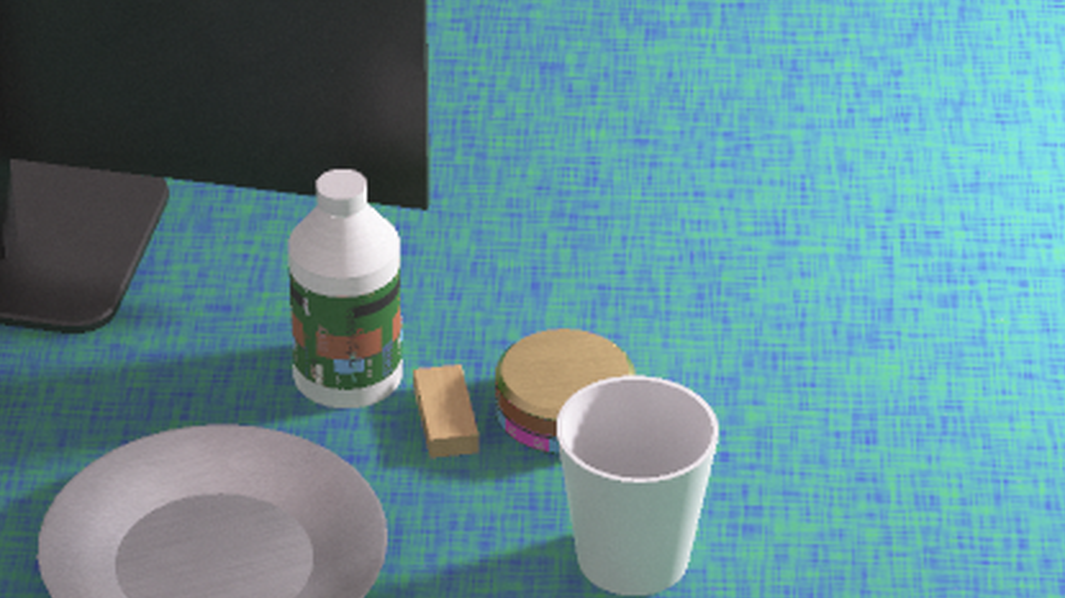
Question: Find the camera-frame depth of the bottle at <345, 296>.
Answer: 205 cm

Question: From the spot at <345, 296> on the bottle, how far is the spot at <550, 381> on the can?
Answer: 13 cm

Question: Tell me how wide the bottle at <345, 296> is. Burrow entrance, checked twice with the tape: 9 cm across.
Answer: 6 cm

